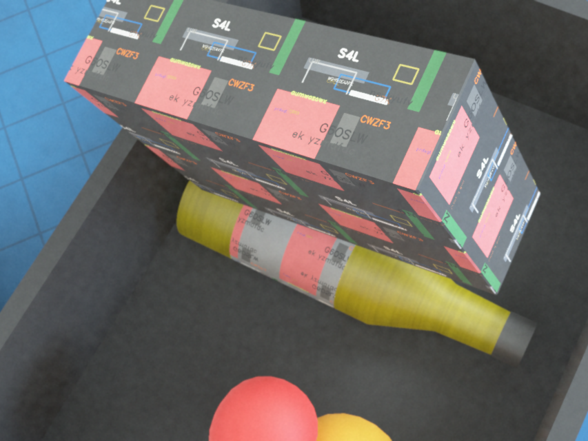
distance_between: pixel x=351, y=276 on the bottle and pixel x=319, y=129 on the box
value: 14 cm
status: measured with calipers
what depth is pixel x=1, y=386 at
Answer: 40.8 cm
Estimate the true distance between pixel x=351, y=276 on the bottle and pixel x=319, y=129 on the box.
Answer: 14 cm
